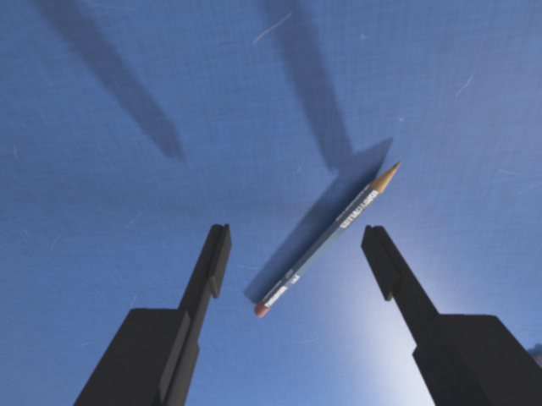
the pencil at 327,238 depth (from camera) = 13.2 centimetres
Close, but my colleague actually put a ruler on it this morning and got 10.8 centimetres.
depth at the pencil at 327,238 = 10.8 centimetres
